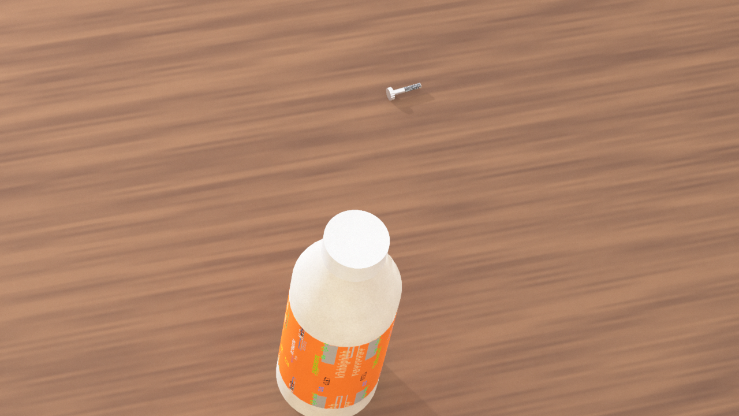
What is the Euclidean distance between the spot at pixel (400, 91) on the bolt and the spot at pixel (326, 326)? 8.7 in
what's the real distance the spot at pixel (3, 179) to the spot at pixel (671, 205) 14.1 in
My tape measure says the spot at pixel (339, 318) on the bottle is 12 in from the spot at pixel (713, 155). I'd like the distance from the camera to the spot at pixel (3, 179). 46.1 in
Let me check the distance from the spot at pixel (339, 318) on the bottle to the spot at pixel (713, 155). 12 in
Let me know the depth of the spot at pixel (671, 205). 47.6 in
